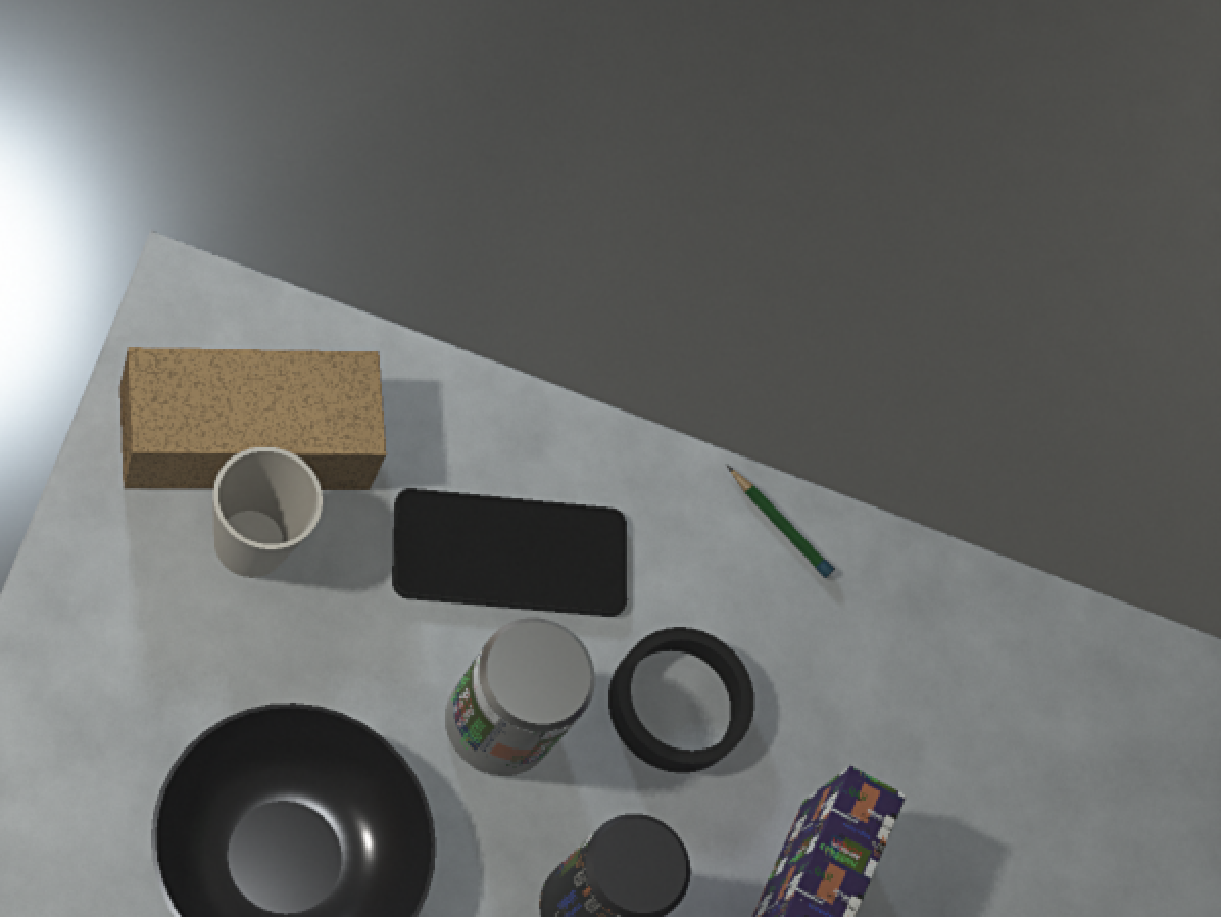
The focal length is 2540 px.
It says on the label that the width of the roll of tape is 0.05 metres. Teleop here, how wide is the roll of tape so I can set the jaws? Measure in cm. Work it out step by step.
Actual span = 5.0 cm (as stated)
So the width is 5.0 cm.
